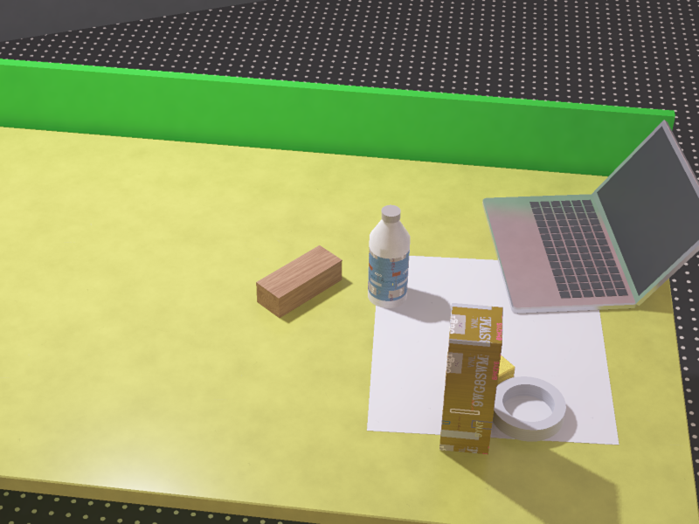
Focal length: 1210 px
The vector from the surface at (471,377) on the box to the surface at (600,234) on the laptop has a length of 0.6m.
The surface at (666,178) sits 2m from the camera.
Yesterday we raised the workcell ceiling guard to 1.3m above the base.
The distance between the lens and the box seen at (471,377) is 1.6m.
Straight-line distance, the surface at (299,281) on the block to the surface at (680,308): 1.4m.
